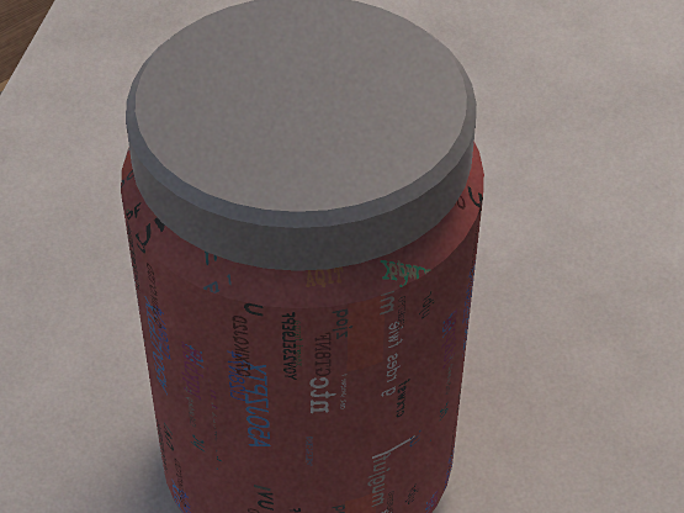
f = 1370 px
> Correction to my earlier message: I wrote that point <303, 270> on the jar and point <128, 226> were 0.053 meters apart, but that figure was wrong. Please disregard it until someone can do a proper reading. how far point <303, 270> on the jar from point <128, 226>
0.04 meters.
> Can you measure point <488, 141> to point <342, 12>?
0.158 meters.
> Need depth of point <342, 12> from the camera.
0.278 meters.
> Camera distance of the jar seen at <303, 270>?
0.25 meters.
